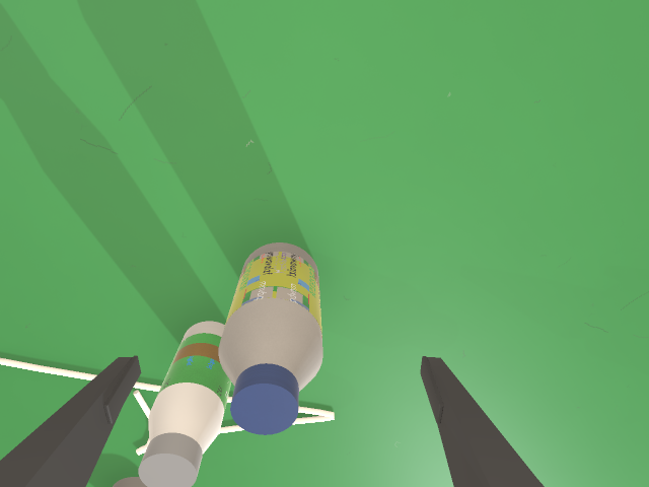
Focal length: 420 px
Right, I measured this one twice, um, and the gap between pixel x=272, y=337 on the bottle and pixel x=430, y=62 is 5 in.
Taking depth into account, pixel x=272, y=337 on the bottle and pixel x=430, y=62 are 5 in apart.
